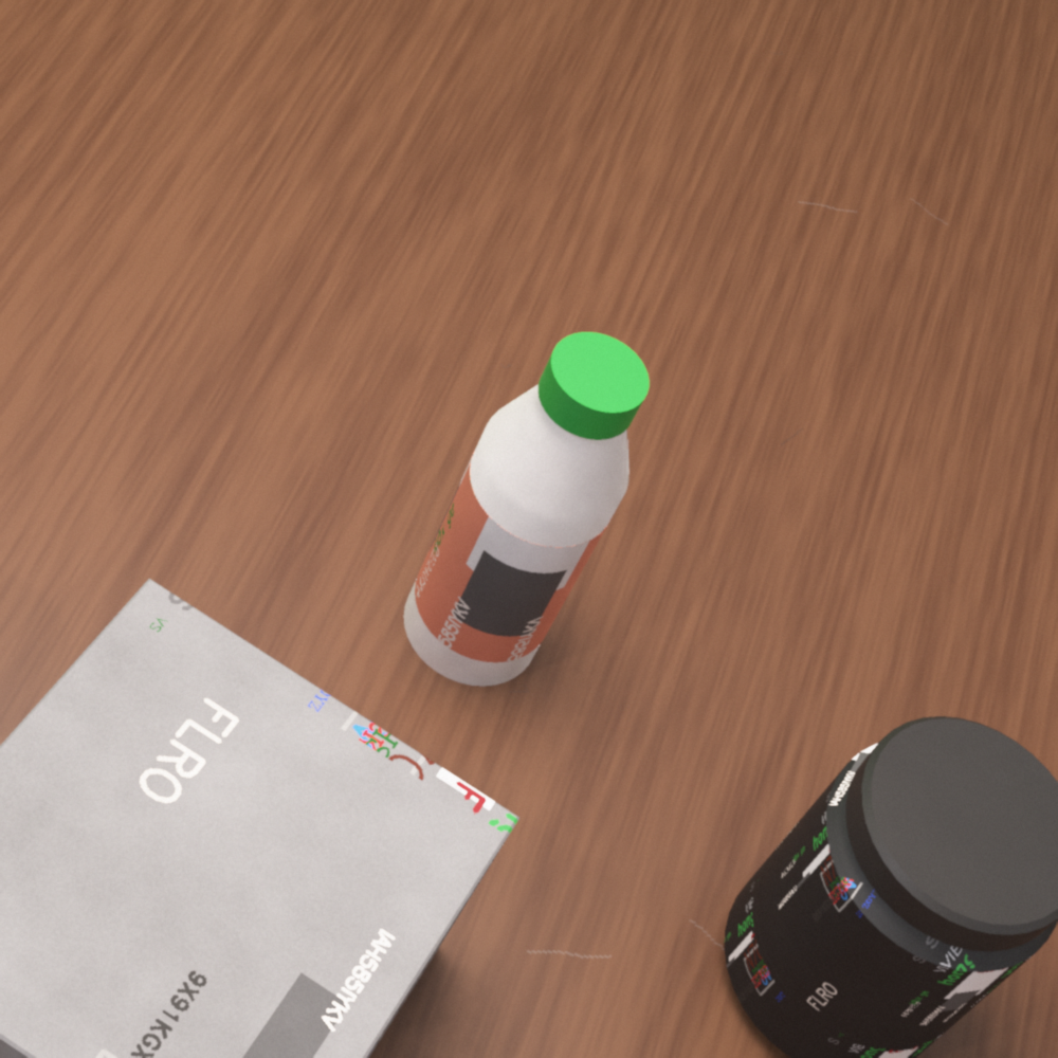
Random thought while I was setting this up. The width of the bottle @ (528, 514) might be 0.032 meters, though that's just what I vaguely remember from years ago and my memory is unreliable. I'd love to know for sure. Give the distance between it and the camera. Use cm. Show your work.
Physical span: about 4.6 cm
Edges: (463, 474), (596, 541)
Span in the image = sqrt((596 - 463)^2 + (541 - 474)^2) = 149 px
Focal length: about 2100 px
Depth = focal length * physical span / span in the image = 2100 * 4.6 / 149 = 64.8 cm
